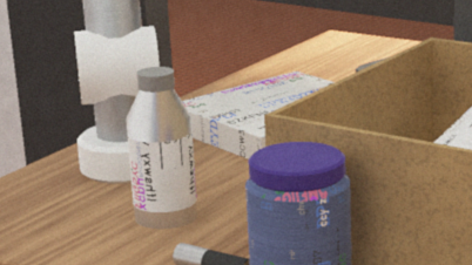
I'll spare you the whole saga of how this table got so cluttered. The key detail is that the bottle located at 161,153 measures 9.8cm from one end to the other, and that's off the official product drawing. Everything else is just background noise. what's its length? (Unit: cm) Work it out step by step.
True span ~ 9.8 cm (your figure)
Answer: 9.8 cm
